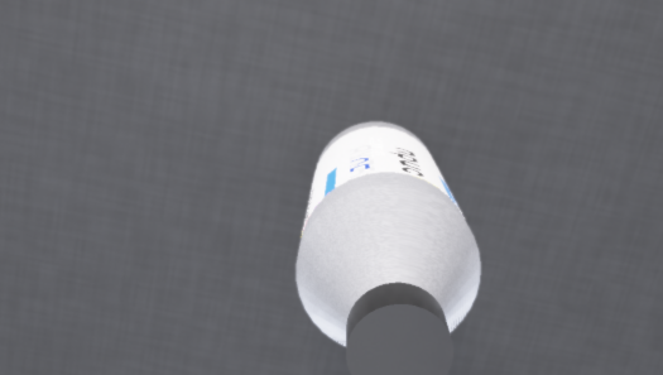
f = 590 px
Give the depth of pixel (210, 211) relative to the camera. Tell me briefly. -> That's 33.5cm.
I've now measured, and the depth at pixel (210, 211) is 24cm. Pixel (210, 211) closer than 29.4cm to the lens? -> yes
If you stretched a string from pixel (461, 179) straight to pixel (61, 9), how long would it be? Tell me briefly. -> Straight line: 16.4cm.
